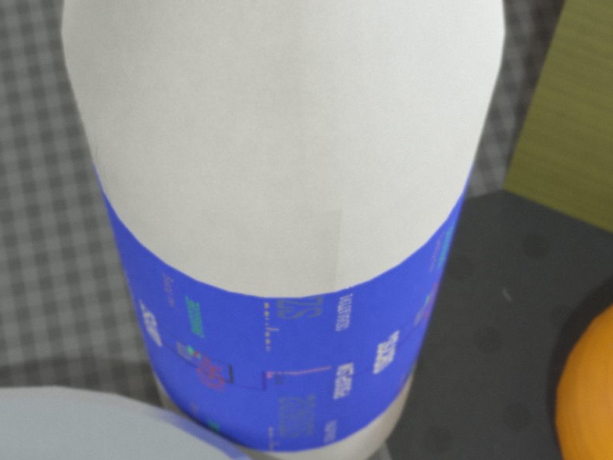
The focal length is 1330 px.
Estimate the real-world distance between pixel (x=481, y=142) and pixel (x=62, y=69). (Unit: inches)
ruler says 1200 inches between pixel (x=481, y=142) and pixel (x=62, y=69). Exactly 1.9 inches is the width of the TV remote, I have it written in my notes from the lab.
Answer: That 1200 inches doesn't fit this picture. I'd estimate 5.5 inches.
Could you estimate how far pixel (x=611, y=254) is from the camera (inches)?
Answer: I'd say 16.4 inches.
